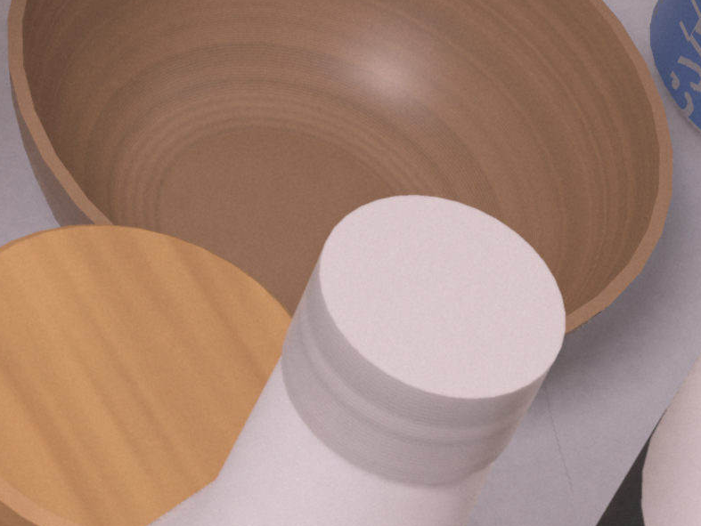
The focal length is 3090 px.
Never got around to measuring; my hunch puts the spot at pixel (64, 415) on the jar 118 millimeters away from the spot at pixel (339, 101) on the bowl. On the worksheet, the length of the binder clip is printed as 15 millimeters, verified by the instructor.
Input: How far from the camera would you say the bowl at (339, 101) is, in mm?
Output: 695
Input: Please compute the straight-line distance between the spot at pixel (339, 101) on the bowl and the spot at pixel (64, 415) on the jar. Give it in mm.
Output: 209
